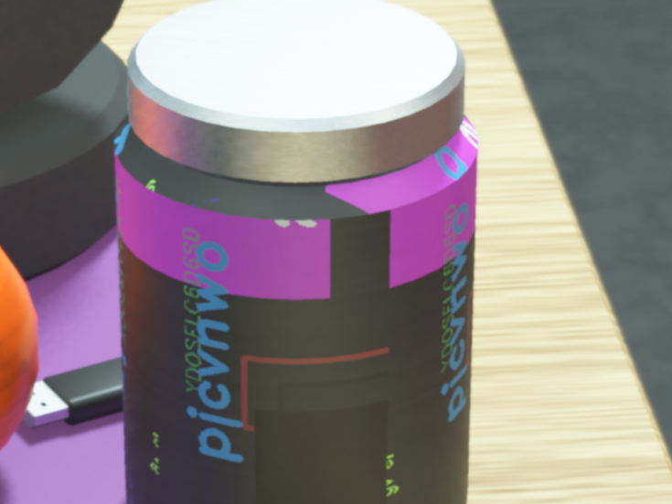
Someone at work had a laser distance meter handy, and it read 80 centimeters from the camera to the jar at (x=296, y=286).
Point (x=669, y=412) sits 310.9 centimeters from the camera.
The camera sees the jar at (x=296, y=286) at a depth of 80 centimeters.
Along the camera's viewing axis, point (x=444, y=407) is 84.2 centimeters out.
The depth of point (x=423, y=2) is 124.3 centimeters.
